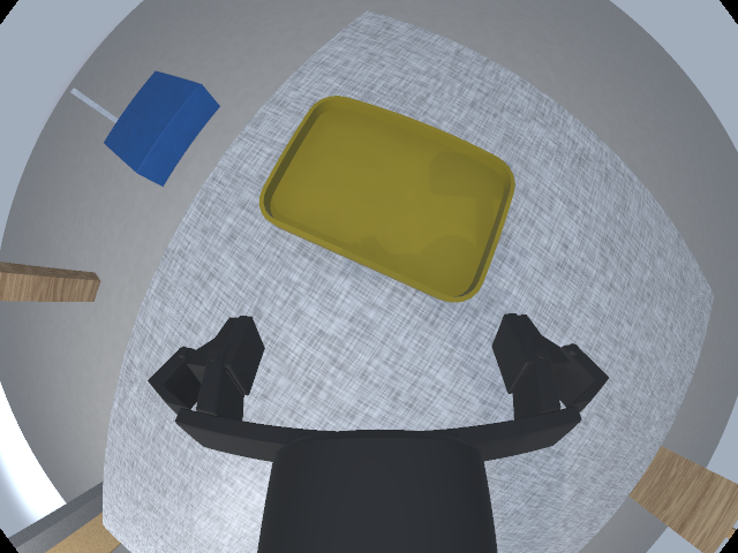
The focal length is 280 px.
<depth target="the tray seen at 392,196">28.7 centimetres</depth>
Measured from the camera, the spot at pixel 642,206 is 27.9 centimetres away.
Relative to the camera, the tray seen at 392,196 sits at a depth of 28.7 centimetres.
